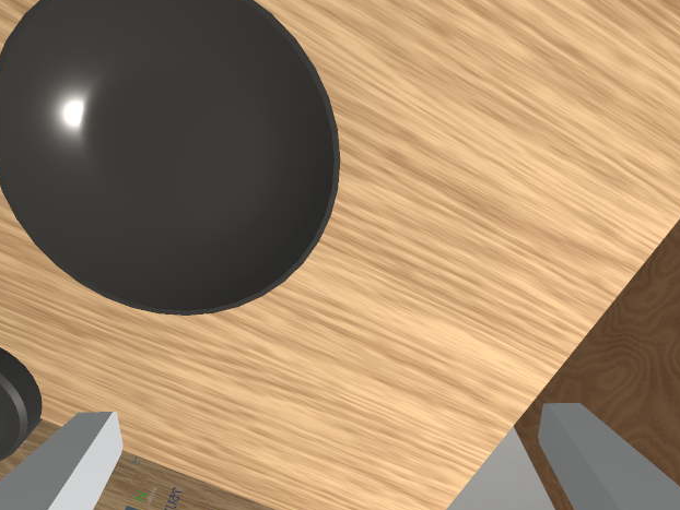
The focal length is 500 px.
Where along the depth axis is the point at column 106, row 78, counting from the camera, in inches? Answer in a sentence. It's about 10 in away.
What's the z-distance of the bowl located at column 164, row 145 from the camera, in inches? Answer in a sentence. The bowl located at column 164, row 145 sits about 11 in away.
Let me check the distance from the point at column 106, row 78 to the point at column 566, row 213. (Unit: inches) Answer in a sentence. It comes to 10 in.
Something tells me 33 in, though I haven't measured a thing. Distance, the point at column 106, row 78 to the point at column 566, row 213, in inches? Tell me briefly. Straight line: 10 in.
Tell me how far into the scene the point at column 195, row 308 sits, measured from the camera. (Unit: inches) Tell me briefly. Maybe 11 in.
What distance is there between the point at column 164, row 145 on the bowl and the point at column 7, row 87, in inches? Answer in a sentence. I'd say 3 in.
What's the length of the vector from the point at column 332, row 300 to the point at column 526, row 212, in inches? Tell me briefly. Roughly 5 in in a straight line.
